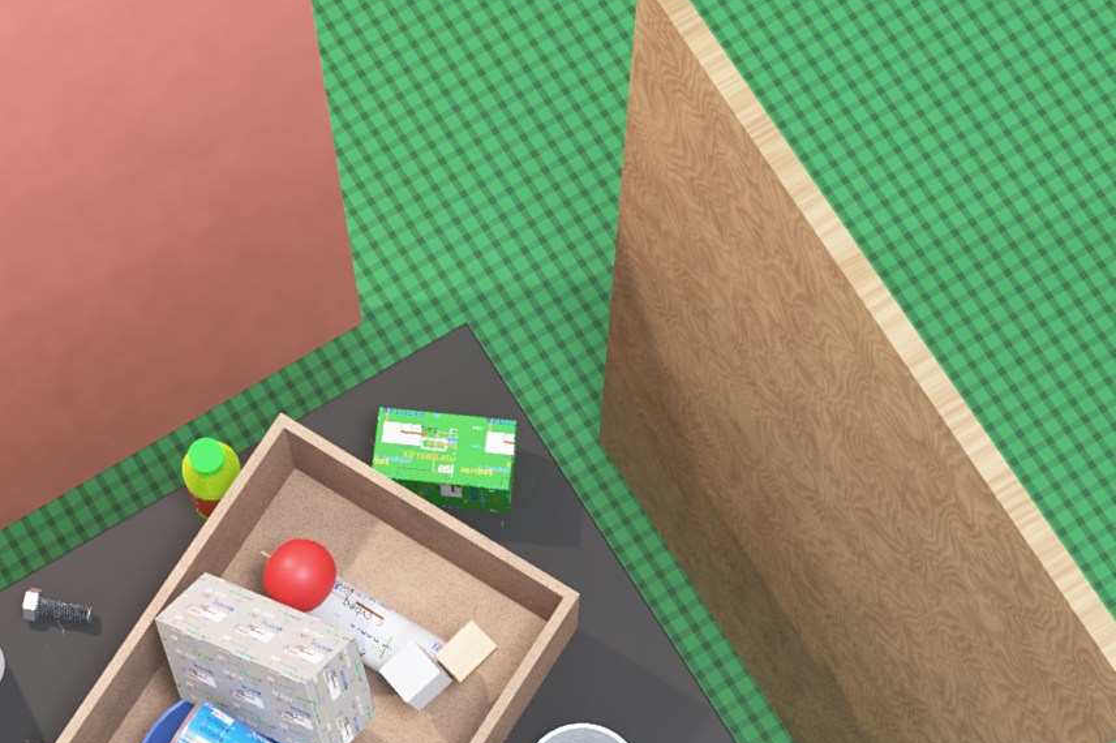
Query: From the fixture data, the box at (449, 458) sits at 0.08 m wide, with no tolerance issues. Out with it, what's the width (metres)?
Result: 0.08 m
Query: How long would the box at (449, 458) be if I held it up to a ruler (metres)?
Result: ~0.11 m
